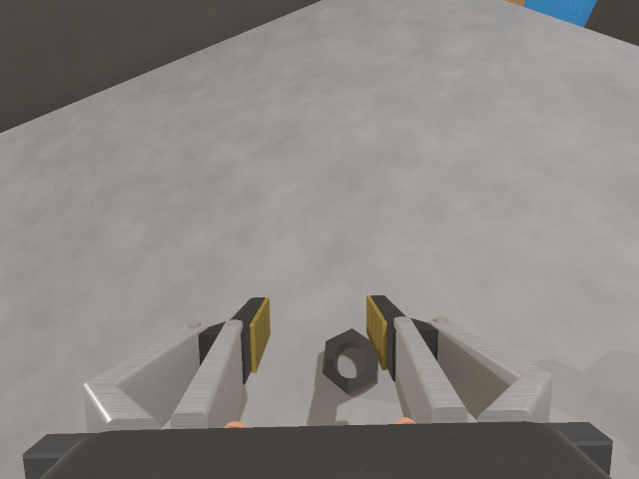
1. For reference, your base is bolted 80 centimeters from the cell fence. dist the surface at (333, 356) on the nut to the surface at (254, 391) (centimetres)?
7.3 cm
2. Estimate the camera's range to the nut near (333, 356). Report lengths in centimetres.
20.5 cm
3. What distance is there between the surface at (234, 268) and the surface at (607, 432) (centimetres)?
30.1 cm
